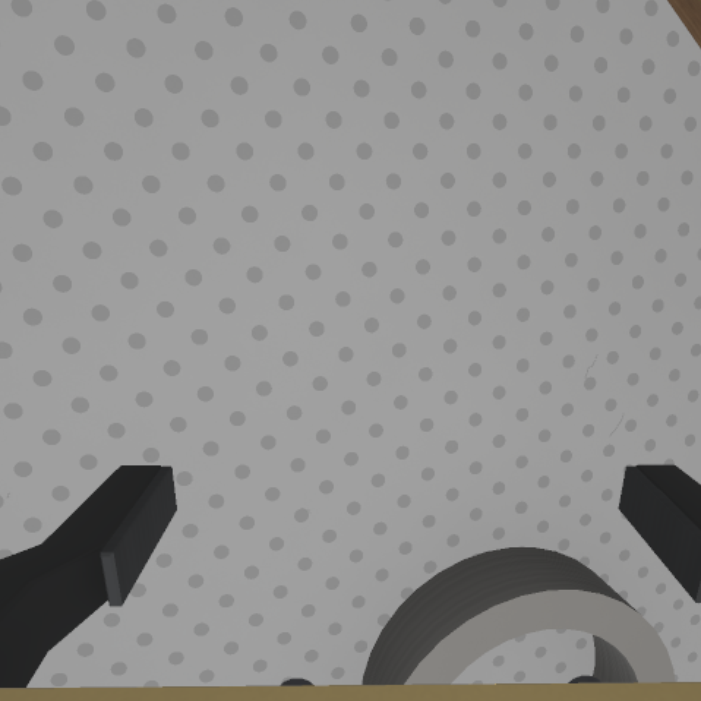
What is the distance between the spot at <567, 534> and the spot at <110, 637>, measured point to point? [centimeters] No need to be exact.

15 centimeters

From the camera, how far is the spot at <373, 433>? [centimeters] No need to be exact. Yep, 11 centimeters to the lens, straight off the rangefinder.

11 centimeters

